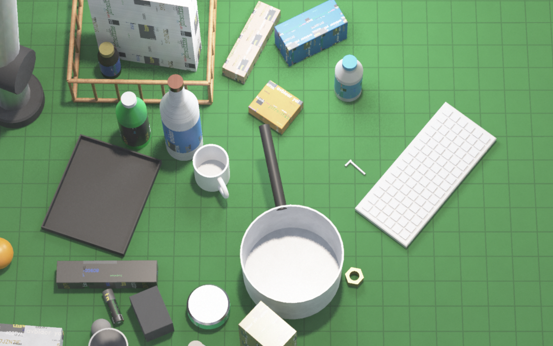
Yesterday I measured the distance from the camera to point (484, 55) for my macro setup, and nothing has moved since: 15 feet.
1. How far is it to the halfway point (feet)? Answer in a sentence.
Going by the figure you gave, it's 7.5 feet.
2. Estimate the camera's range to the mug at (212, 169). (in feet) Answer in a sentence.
The depth of the mug at (212, 169) is 14.6 feet.
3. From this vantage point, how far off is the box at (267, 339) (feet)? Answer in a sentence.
In camera coordinates, the box at (267, 339) has a depth of 13.4 feet.
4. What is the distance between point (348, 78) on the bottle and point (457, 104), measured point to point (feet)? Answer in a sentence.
Point (348, 78) on the bottle and point (457, 104) are 1 foot apart.
